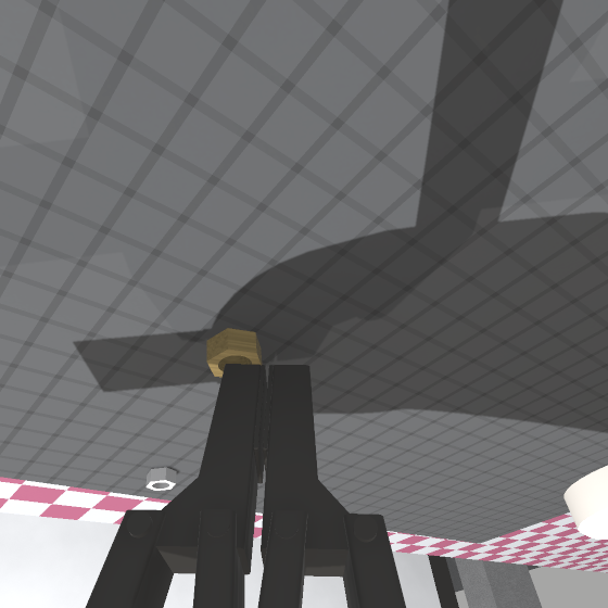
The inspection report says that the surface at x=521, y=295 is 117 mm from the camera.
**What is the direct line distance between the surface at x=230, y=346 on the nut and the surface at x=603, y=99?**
The surface at x=230, y=346 on the nut and the surface at x=603, y=99 are 82 mm apart.

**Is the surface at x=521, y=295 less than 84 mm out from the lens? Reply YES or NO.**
NO

